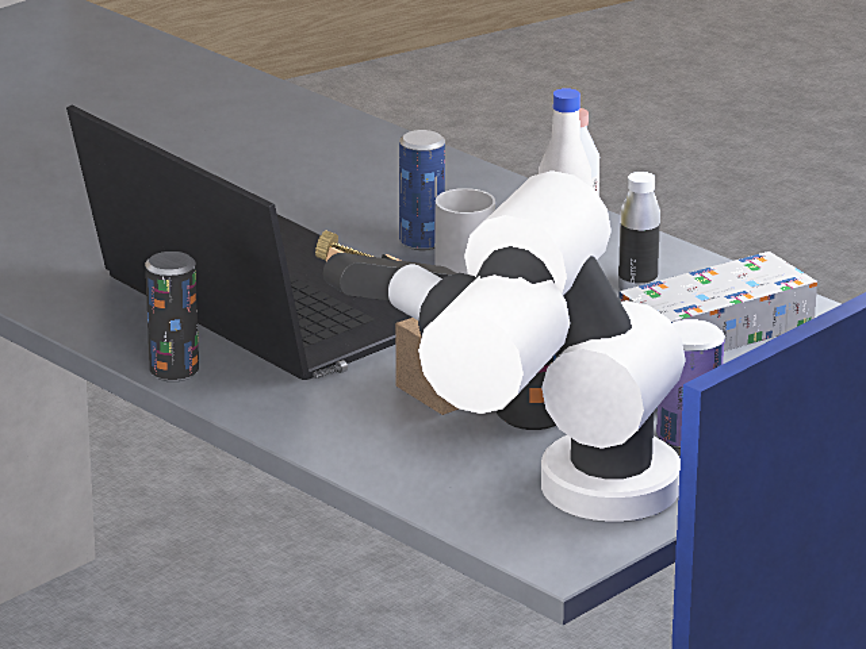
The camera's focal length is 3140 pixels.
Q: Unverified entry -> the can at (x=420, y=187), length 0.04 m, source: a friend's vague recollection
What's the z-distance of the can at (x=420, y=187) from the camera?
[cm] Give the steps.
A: Real size: about 14.0 cm
Opposite edges: (422, 130), (422, 249)
Apparent size = 249 - 130 = 119 px
Depth = focal length * real size / apparent size = 3140 * 14.0 / 119 = 369.4 cm
